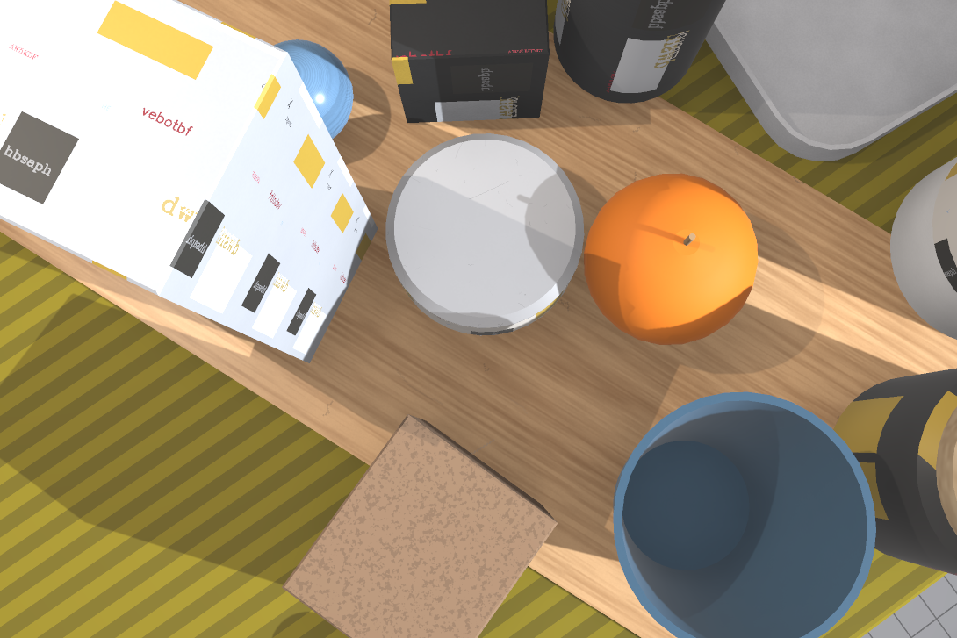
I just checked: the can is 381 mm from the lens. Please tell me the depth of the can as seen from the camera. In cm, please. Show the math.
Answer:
Distance from the camera = 38.1 cm, as given
No estimate is needed, so the answer is 38.1 cm.
